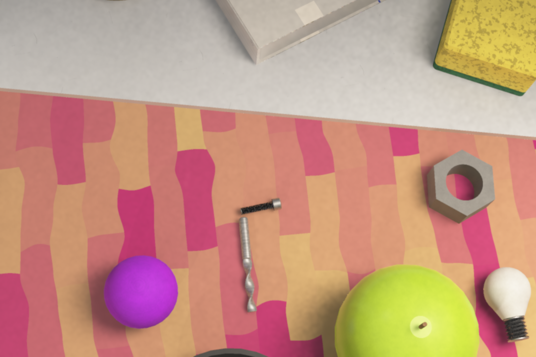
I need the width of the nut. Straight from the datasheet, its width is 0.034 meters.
Measured across, the nut comes to 0.034 meters.

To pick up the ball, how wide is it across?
The width of the ball is 0.03 meters.

